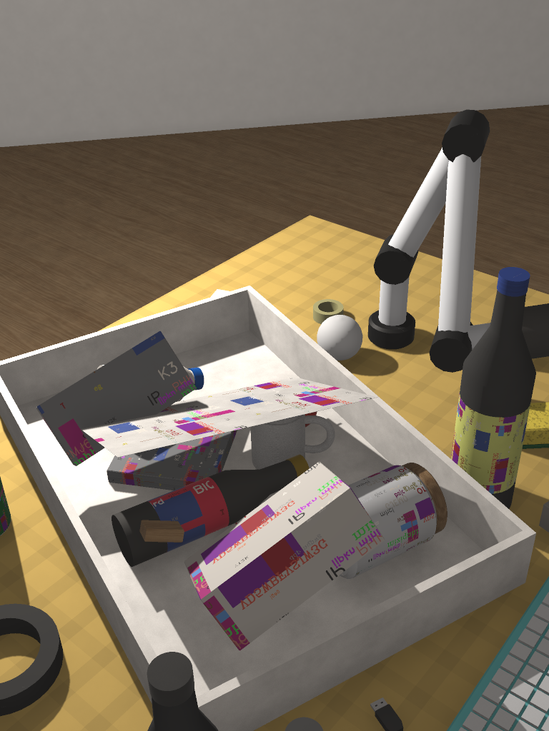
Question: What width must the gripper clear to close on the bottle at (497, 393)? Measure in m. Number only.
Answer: 0.074

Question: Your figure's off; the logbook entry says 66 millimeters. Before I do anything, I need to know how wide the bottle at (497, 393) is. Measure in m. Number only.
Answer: 0.066

